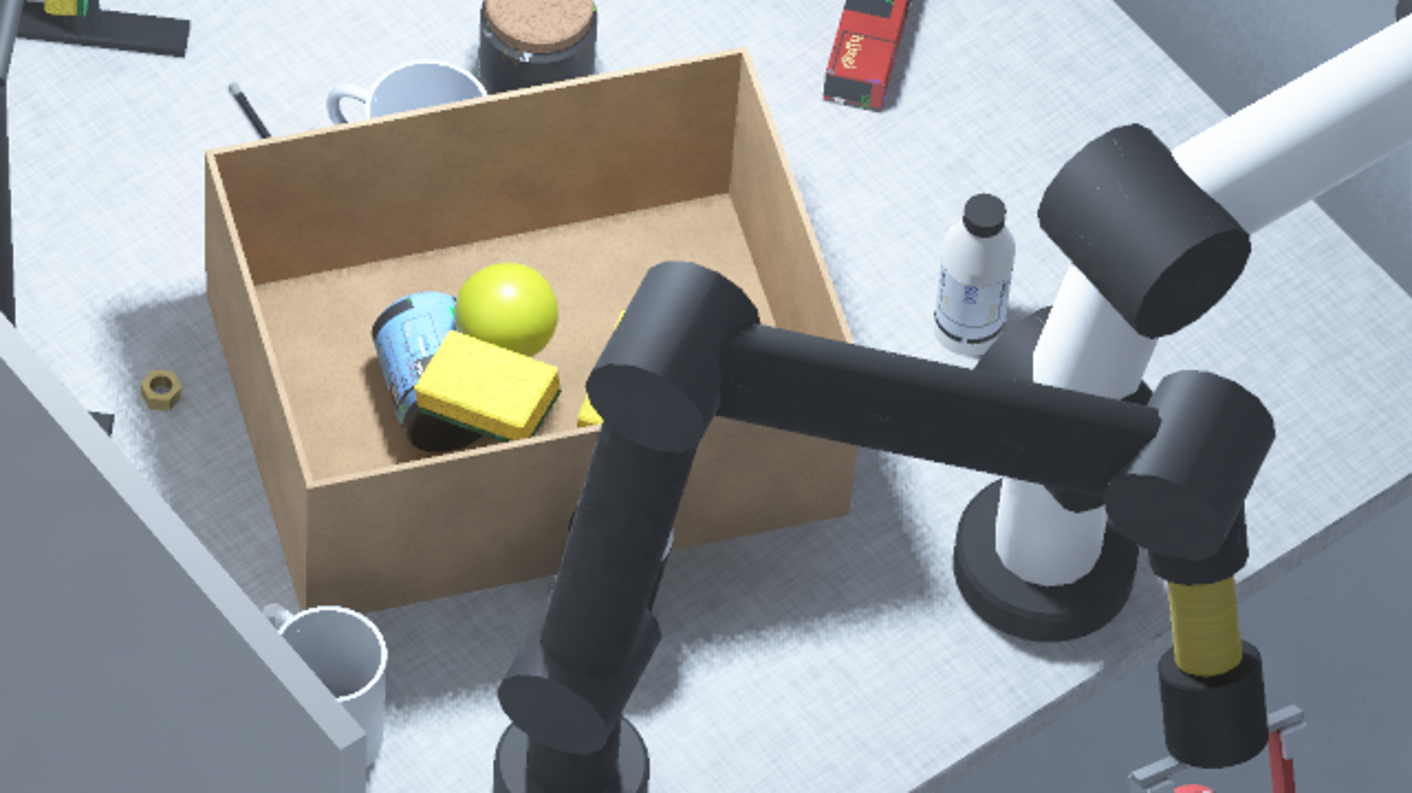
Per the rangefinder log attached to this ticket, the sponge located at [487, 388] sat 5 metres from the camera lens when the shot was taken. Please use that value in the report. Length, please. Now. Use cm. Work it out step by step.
Depth = 500.0 cm, as given
Edges: (428, 368), (548, 411)
Span in pixels = √((548 − 428)² + (411 − 368)²) = 127 px
Focal length ≈ 7140 px
True span = depth × span in pixels / focal length = 500.0 × 127 / 7140 = 8.9 cm
